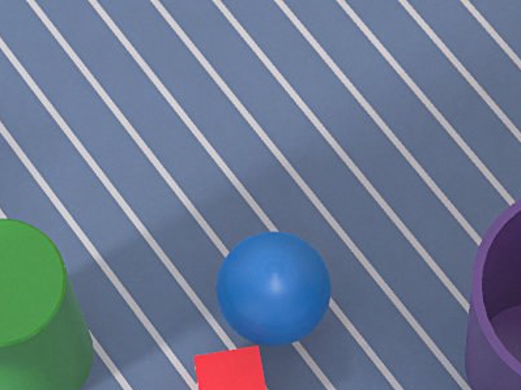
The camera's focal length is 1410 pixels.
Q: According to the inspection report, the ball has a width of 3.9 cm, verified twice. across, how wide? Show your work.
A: Physical size ≈ 3.9 cm (as stated)
There's nothing to calculate: the width is 3.9 cm.
